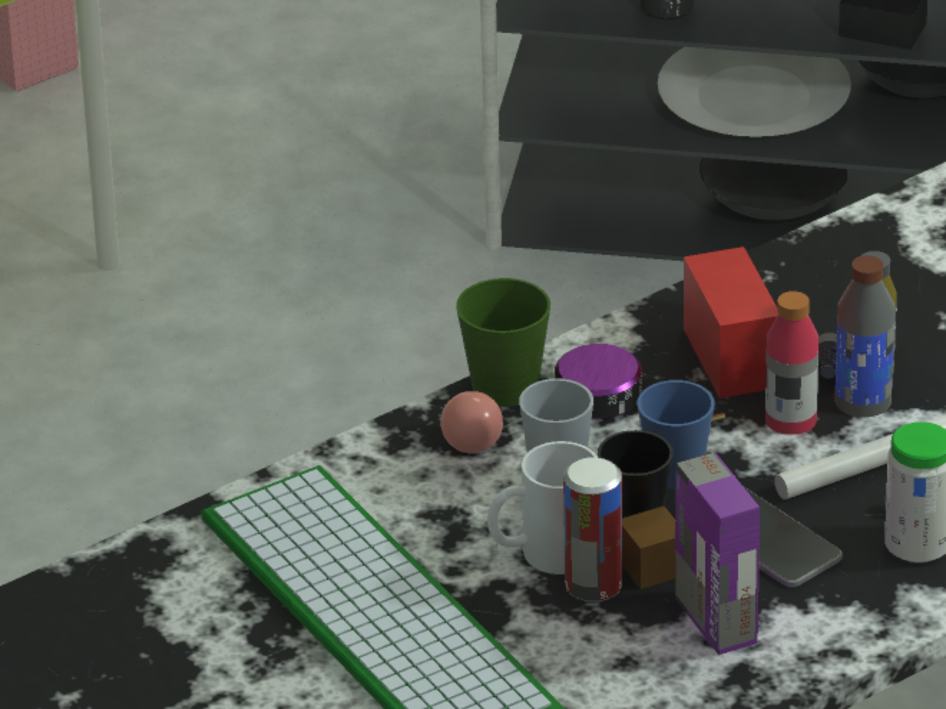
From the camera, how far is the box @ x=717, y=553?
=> 4.41 m
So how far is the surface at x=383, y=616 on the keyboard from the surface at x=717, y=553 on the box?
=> 0.32 m
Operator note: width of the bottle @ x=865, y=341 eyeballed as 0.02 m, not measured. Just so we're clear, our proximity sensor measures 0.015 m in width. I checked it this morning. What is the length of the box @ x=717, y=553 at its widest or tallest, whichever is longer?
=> 0.18 m
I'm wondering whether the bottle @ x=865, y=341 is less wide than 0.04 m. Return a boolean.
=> False
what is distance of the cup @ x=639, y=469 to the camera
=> 4.63 m
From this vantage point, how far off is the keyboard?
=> 4.5 m
